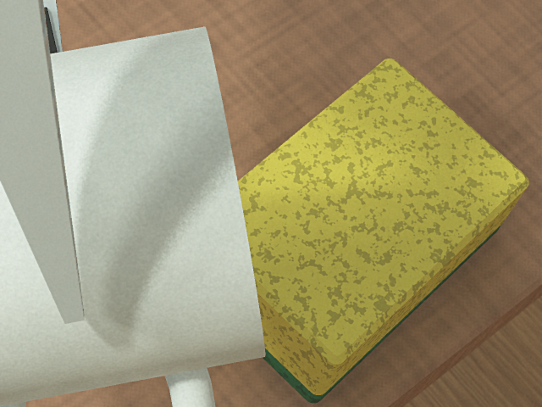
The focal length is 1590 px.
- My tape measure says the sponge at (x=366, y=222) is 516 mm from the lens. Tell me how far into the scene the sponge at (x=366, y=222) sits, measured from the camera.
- 516 mm
